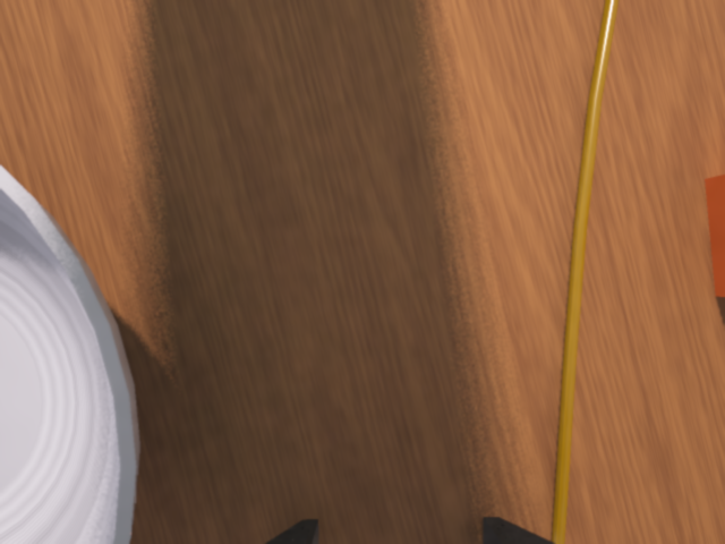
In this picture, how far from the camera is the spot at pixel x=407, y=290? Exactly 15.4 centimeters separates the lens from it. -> 15.4 centimeters from the camera.
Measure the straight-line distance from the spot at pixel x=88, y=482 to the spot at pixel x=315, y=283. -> It comes to 7.7 centimeters.
